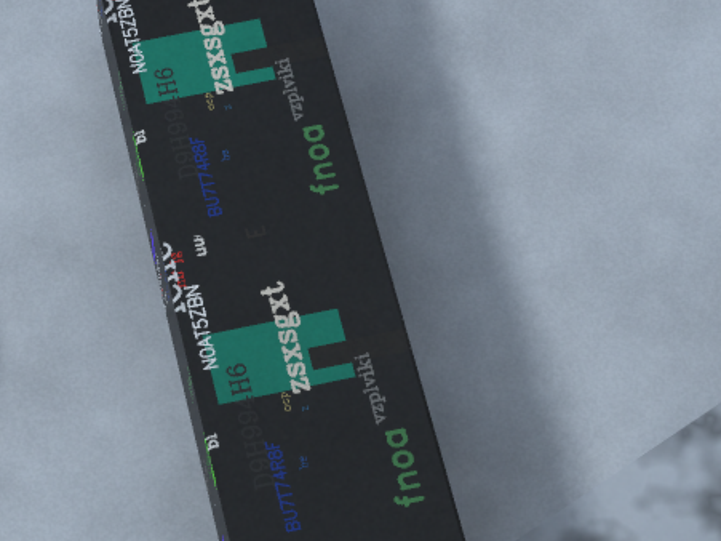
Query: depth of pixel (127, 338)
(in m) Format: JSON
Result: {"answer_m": 0.646}
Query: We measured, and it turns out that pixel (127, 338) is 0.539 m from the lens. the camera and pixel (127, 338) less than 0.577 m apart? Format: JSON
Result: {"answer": true}
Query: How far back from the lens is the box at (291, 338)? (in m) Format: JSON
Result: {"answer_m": 0.506}
